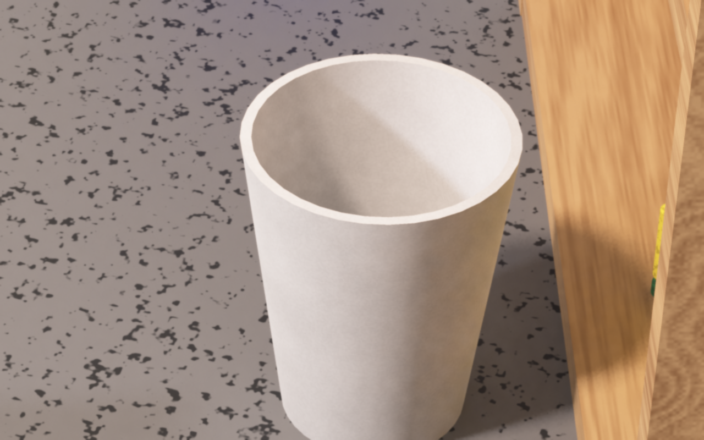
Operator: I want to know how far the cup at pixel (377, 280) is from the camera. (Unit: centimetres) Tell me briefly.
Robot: The cup at pixel (377, 280) sits 70.4 cm from the camera.
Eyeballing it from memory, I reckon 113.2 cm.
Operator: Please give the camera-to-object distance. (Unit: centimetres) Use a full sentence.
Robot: Along the camera's viewing axis, the cup at pixel (377, 280) is 70.4 cm out.
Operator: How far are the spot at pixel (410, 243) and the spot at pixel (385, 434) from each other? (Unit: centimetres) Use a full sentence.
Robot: The segment joining the spot at pixel (410, 243) and the spot at pixel (385, 434) has a length of 7.8 cm.
